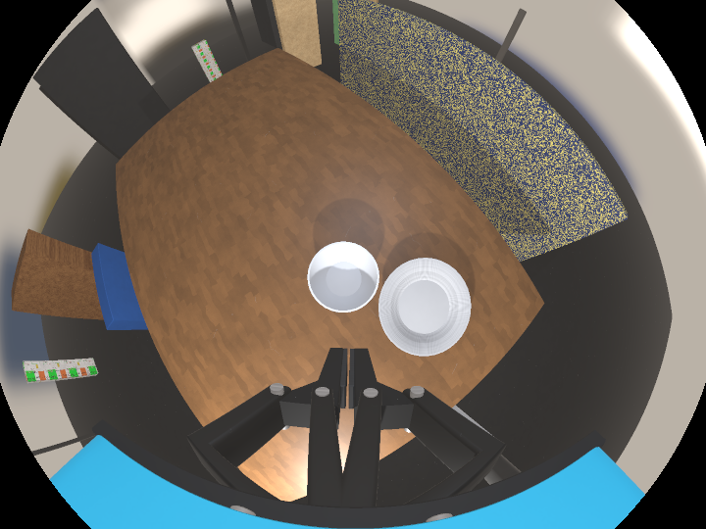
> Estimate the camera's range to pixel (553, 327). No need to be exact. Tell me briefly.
About 122cm.
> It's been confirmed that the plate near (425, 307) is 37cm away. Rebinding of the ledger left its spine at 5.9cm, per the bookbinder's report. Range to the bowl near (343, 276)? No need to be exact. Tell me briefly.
That's 38cm.
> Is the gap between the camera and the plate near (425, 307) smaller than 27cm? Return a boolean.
False
